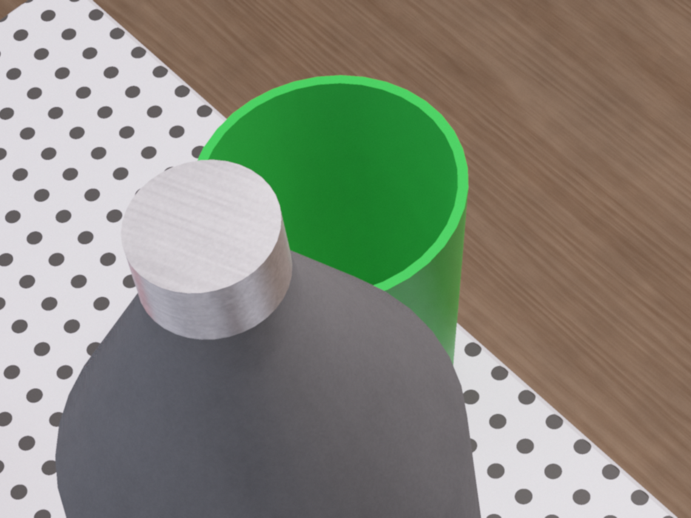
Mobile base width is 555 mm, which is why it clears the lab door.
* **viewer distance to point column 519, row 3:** 2038 mm
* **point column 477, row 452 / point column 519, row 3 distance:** 1298 mm
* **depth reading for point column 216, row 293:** 443 mm
